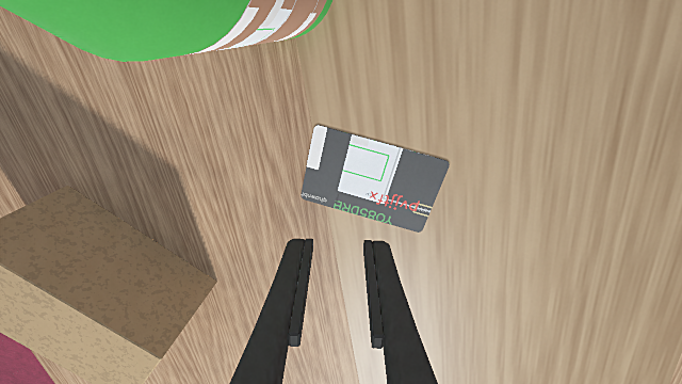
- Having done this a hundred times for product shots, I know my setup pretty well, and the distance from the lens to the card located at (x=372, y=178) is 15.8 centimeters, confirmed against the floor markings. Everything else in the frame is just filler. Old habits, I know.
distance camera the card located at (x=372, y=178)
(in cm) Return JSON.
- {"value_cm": 15.8}
